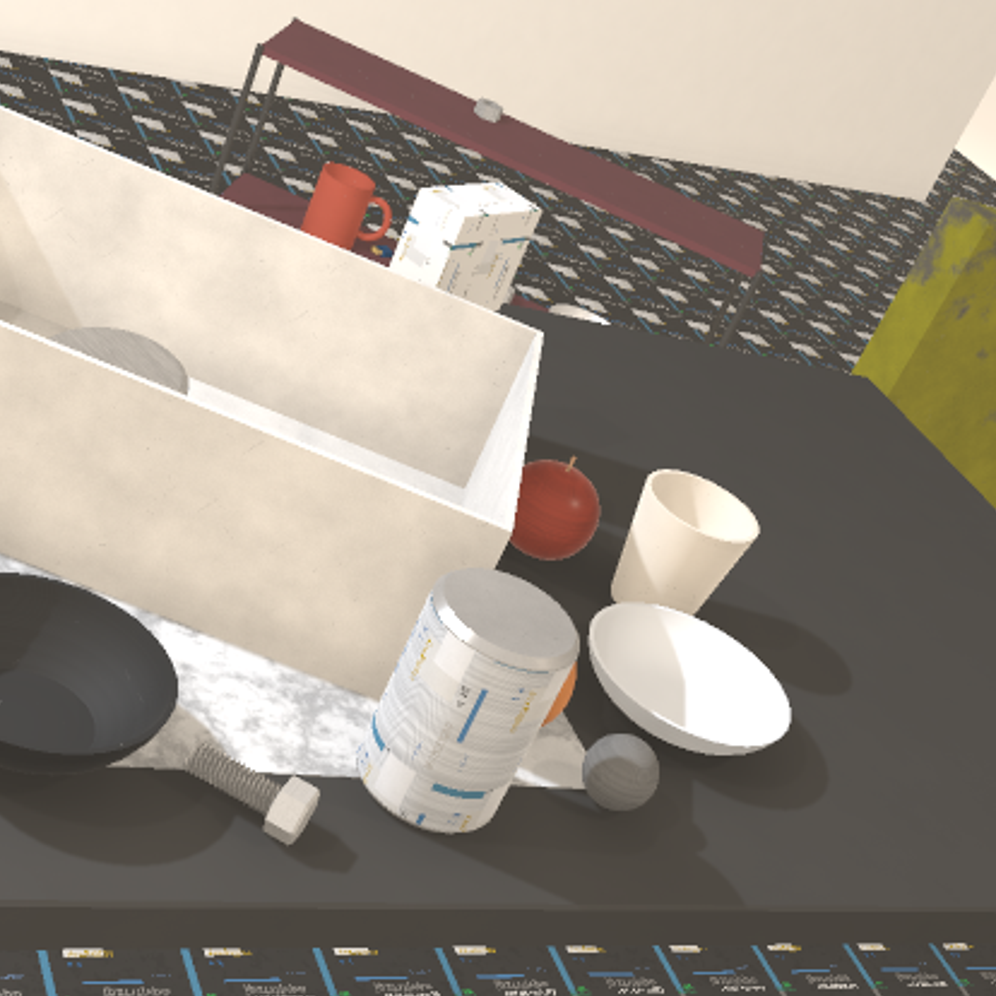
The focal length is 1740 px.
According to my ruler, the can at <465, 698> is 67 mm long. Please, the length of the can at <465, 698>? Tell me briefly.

67 mm end to end.

